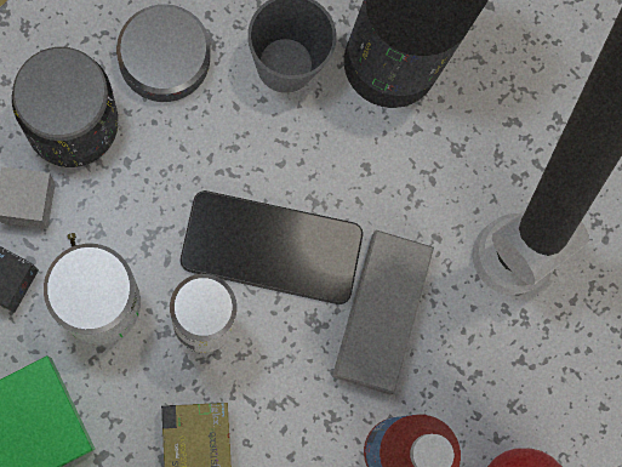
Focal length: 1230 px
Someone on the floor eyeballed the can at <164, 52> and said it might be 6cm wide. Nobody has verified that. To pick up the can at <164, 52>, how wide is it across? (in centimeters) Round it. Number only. 8
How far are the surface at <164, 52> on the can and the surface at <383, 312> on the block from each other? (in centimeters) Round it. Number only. 30
